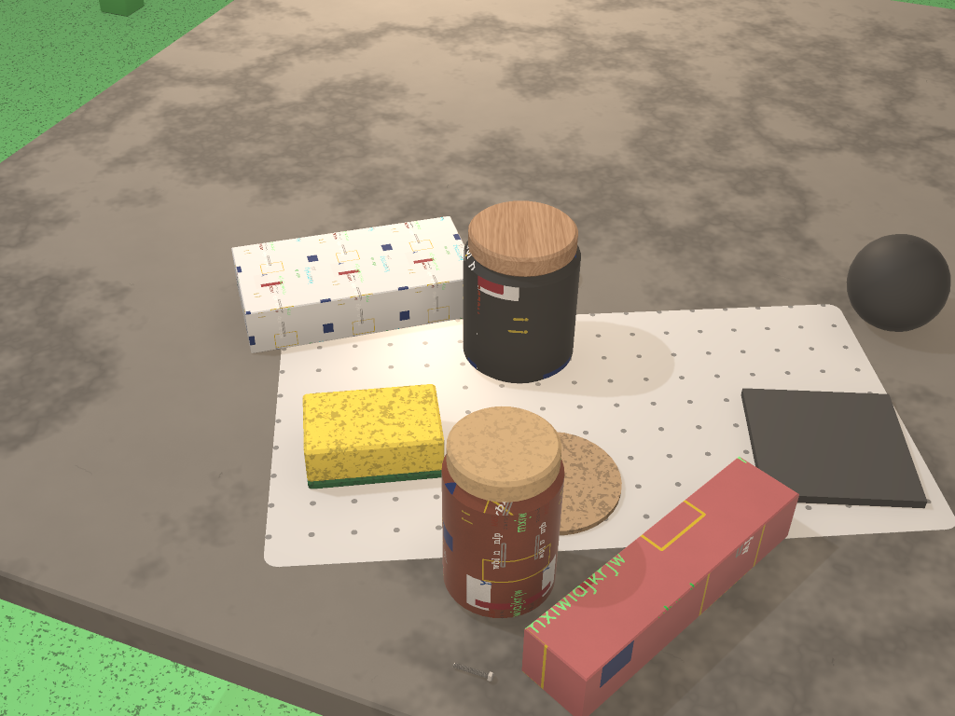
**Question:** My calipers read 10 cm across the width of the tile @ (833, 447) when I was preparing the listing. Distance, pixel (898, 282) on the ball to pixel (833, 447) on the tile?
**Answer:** Roughly 13.8 cm.

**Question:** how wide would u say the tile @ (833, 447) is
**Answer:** 10 cm.

